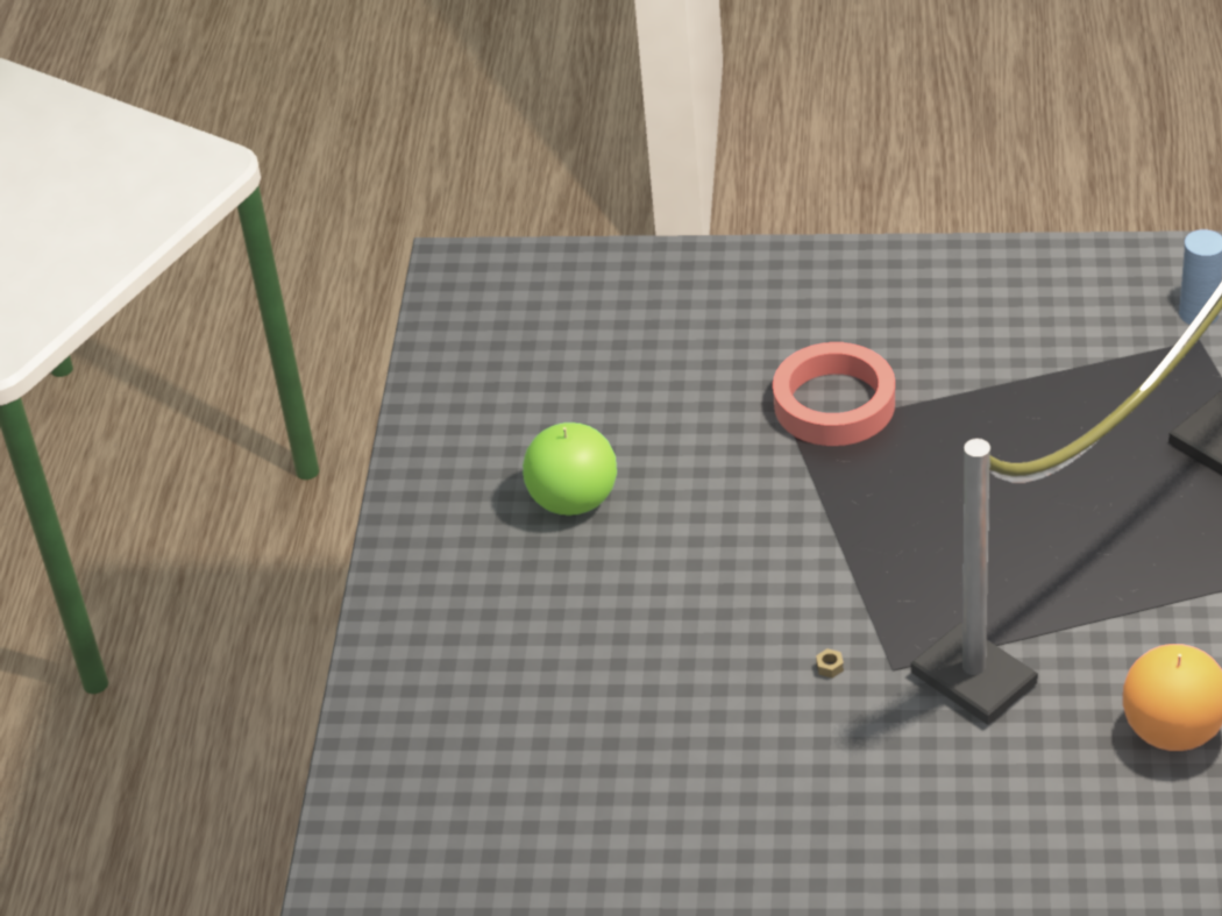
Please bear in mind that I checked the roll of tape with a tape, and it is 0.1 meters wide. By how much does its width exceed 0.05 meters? 0.05 meters.
